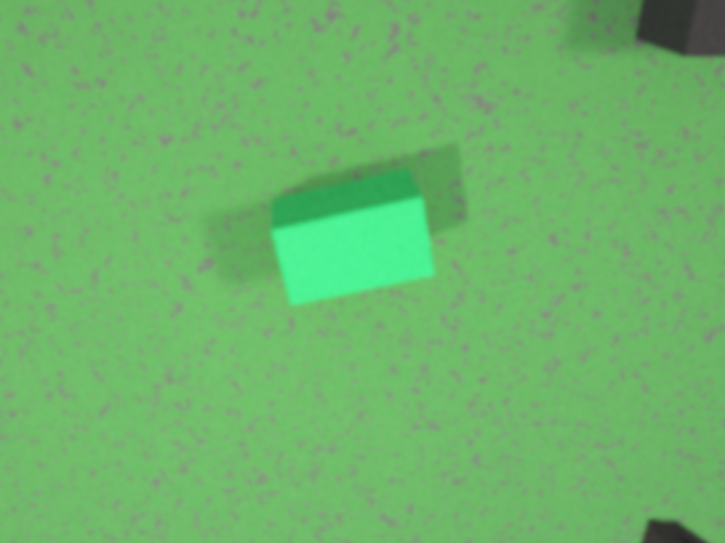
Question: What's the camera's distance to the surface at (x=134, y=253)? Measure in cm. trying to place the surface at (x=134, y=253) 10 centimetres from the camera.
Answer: 37.2 cm

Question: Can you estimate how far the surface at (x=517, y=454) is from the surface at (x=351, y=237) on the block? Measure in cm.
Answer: 17.2 cm

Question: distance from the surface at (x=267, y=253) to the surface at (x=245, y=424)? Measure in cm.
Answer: 9.6 cm

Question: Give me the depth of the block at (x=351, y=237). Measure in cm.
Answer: 33.5 cm

